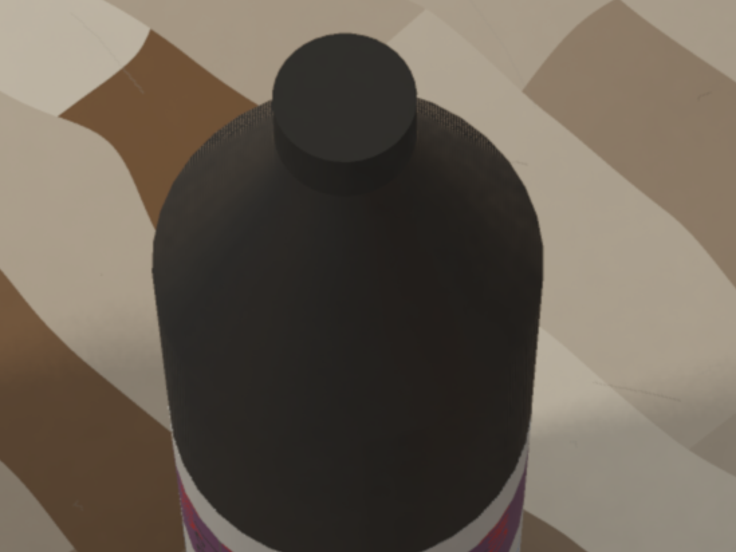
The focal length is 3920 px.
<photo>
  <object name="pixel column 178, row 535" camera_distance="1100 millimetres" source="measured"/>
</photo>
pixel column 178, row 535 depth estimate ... 1100 millimetres
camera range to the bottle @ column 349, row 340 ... 844 millimetres
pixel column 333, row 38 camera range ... 814 millimetres
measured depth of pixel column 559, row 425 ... 1114 millimetres
